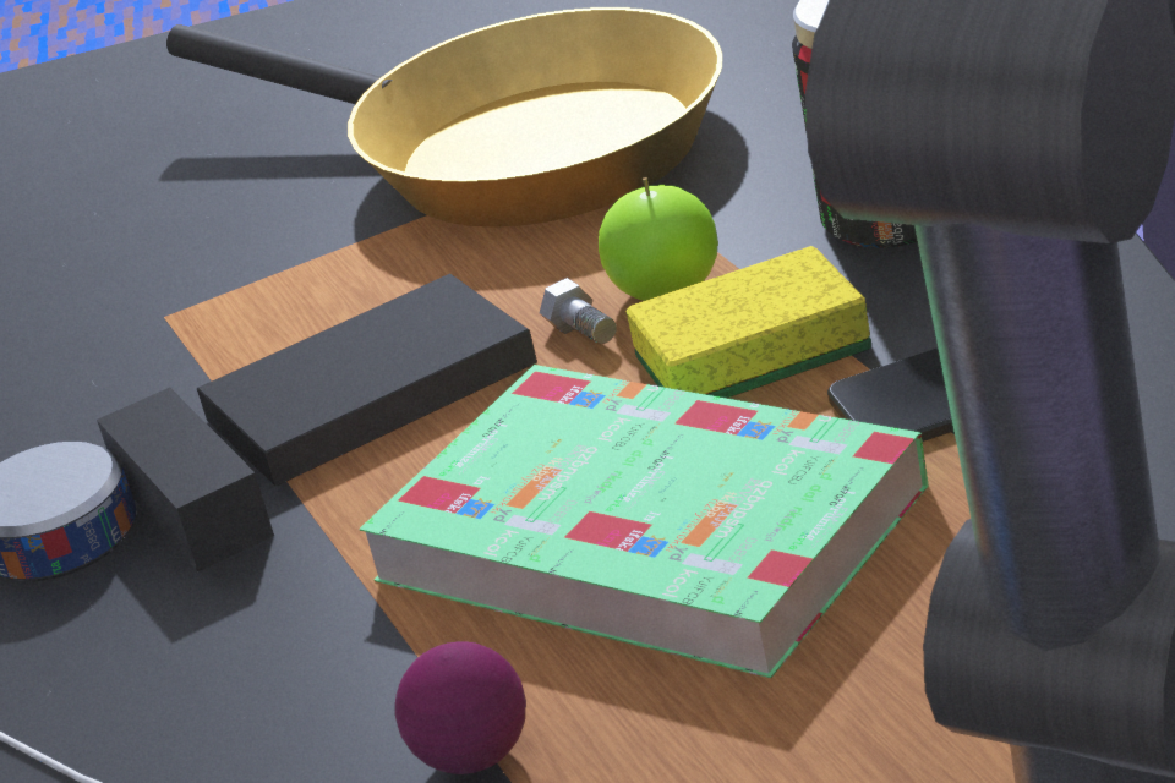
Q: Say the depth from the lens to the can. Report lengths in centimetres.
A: 128.5
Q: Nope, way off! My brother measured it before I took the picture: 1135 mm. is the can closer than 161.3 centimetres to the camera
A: yep
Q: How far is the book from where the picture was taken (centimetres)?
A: 104.5
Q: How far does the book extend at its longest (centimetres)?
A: 20.5
